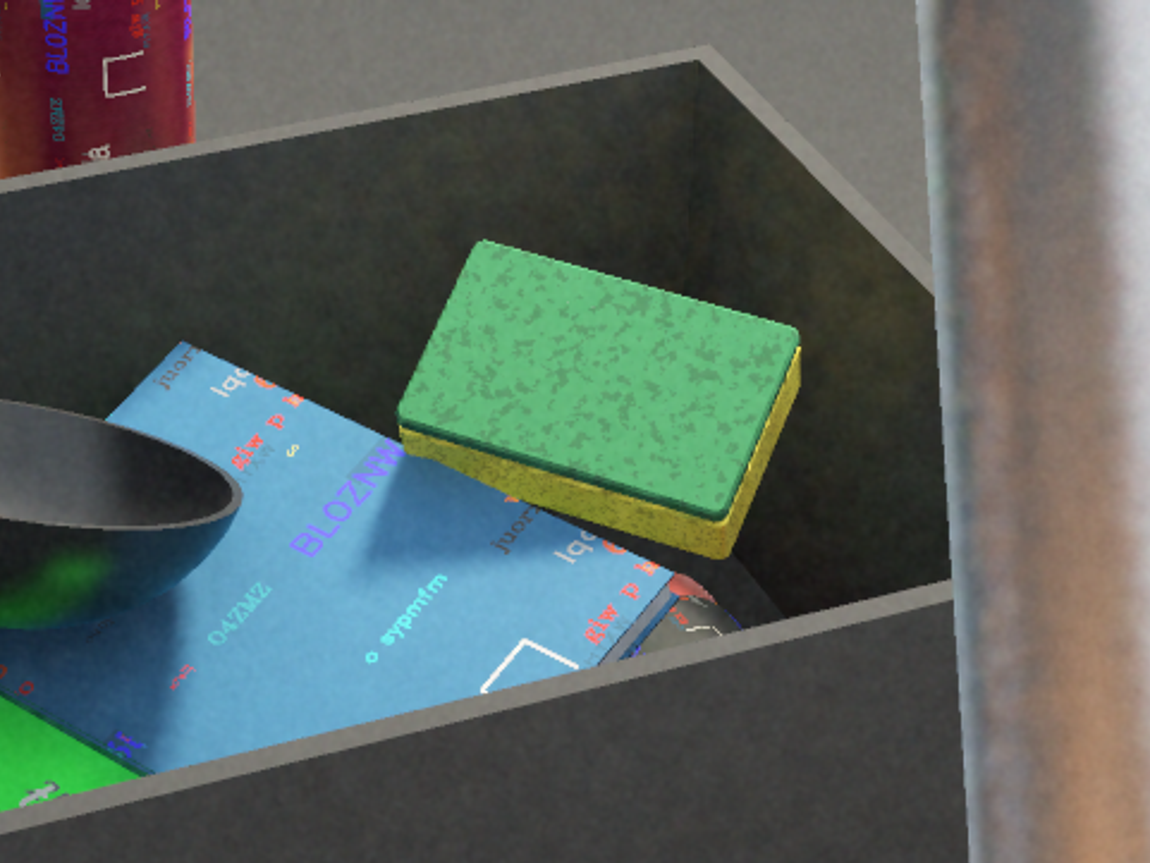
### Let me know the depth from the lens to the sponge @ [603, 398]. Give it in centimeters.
103 cm

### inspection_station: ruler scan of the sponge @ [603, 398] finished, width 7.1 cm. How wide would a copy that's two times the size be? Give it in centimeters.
14.2 cm

